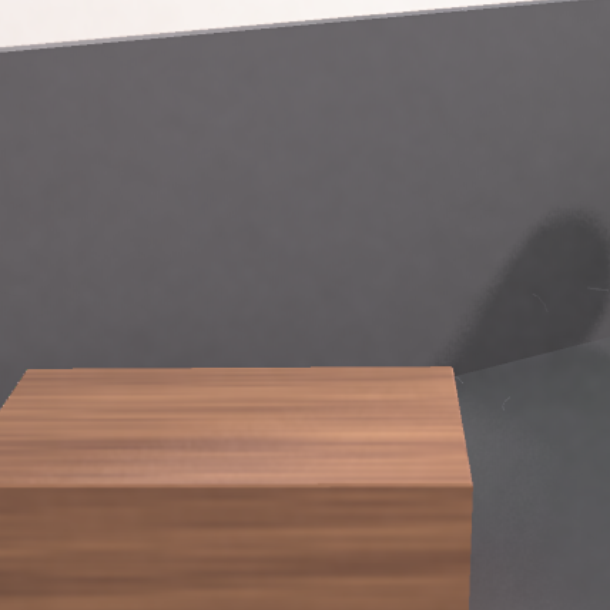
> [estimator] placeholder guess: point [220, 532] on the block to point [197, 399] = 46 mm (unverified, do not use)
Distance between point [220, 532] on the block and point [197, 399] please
About 27 mm.
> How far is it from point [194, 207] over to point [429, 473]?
About 85 mm.
